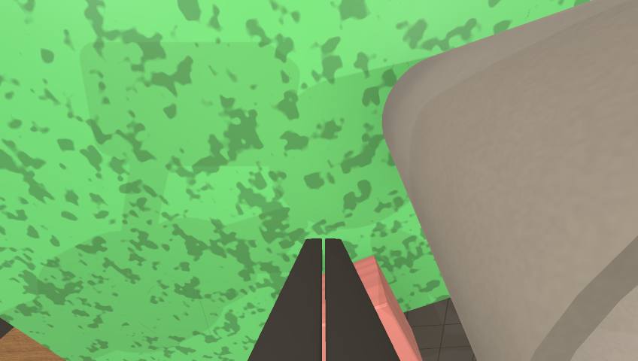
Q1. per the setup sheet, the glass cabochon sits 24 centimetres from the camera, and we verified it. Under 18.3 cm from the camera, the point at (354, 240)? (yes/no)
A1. Yes

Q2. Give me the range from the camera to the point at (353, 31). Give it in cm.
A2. I'd estimate 9 cm.

